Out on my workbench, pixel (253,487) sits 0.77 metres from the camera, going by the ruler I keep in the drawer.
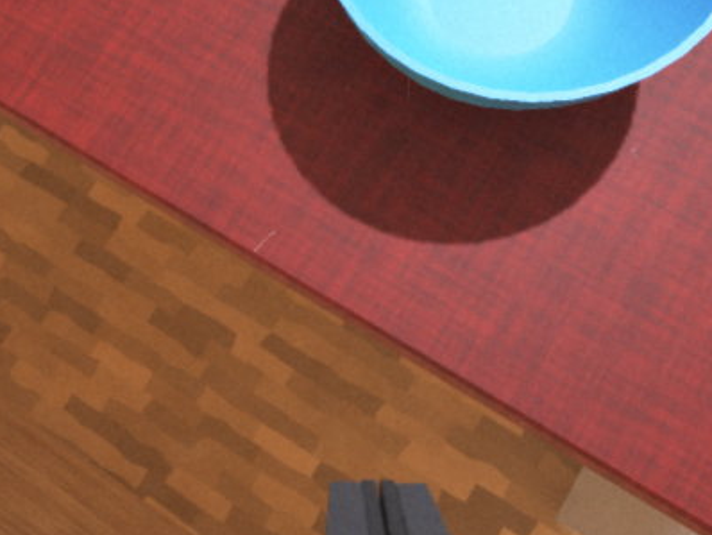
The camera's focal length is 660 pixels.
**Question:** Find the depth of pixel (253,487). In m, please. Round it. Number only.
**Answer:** 0.77

